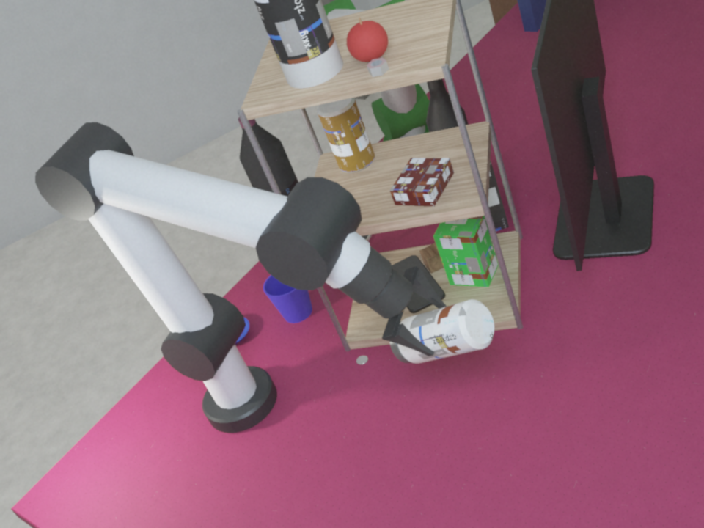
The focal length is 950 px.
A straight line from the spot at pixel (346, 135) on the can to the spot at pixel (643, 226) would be 1.8 ft long.
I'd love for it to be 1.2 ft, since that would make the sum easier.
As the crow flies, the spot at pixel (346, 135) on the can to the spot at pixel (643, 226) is 1.8 ft.
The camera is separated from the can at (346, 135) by 5.2 ft.
